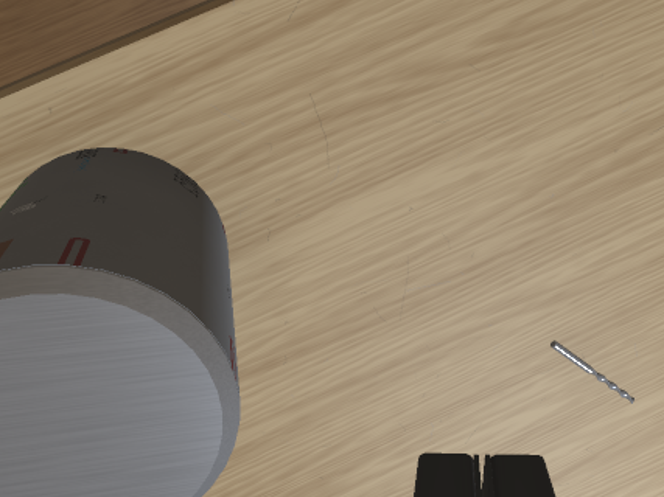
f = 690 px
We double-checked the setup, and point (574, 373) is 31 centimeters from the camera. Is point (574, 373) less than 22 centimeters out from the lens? No
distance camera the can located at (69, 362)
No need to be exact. 15 centimeters
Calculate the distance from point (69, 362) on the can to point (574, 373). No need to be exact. 23 centimeters
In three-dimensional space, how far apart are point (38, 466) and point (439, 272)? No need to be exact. 17 centimeters
